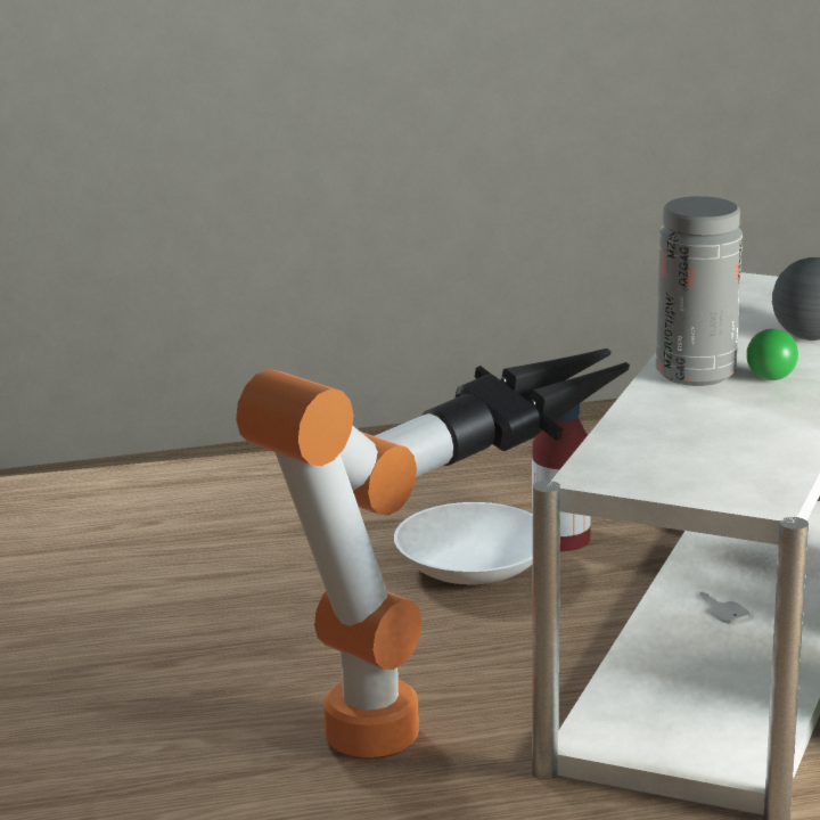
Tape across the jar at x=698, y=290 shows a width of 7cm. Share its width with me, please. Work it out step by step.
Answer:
Physical span: about 7.0 cm (your figure)
There's nothing to calculate: the width is 7.0 cm.
